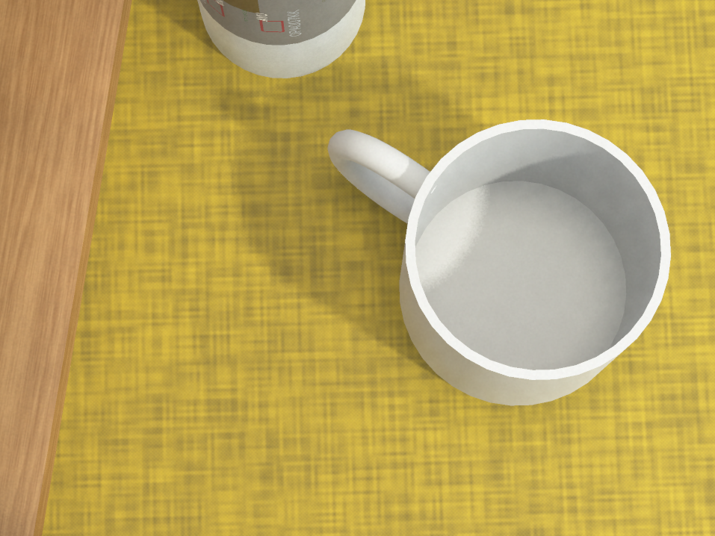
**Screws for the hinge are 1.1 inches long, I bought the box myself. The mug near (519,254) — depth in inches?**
around 25 inches

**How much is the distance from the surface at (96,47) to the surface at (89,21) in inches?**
around 0.4 inches

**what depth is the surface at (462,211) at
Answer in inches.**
around 25.1 inches

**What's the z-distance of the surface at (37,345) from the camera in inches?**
around 24.3 inches

